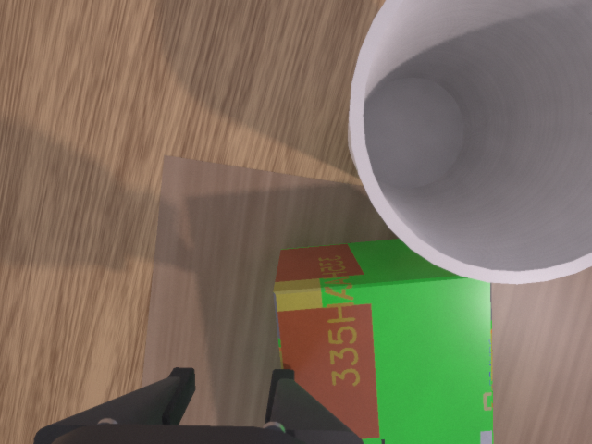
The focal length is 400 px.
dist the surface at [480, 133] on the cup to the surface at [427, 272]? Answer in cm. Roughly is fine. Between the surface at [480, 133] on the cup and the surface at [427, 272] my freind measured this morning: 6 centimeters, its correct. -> 6
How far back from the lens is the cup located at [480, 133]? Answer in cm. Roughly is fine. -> 14
